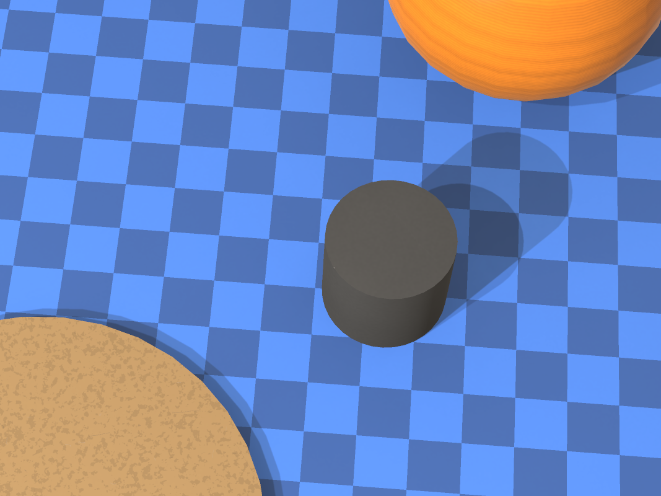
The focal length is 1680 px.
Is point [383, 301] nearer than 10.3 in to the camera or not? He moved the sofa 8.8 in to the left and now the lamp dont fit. No.
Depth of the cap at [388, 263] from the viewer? Somewhere near 13.6 in.
